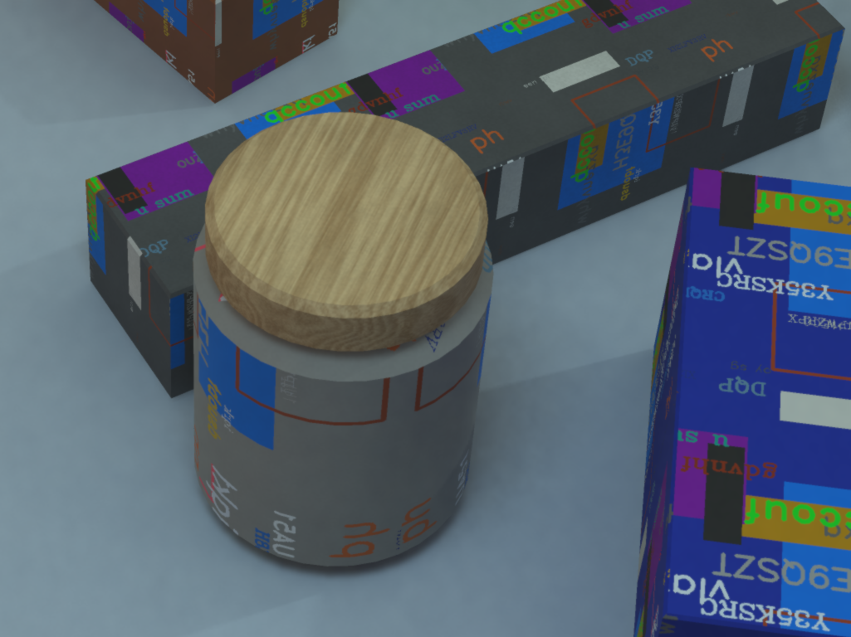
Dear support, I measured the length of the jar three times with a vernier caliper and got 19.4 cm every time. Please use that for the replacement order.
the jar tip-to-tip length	19.4 cm
